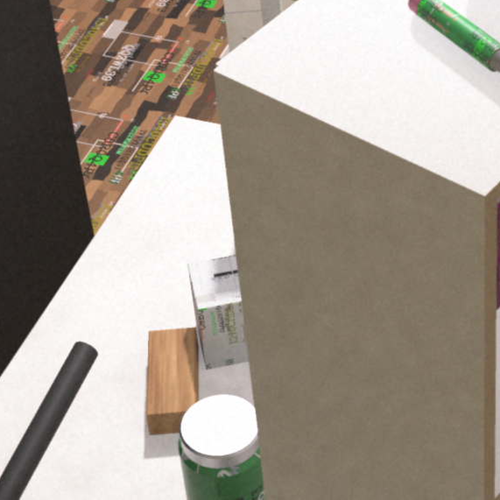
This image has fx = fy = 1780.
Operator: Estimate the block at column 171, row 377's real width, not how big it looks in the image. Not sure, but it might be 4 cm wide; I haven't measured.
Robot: 4.5 cm
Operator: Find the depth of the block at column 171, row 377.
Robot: 156.5 cm
